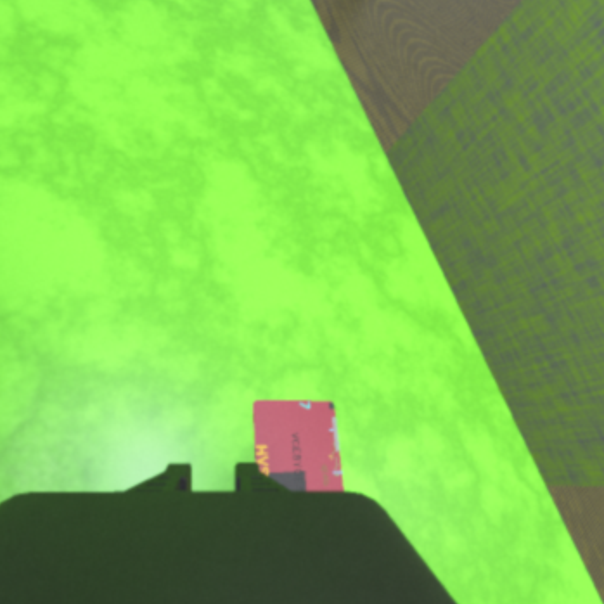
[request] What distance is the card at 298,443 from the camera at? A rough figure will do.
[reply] 0.23 m.
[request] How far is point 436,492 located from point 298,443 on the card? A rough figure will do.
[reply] 0.1 m.
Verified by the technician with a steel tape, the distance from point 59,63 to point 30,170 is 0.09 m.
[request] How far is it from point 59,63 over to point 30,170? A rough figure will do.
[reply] 0.09 m.
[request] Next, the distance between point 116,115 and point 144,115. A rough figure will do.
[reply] 0.02 m.
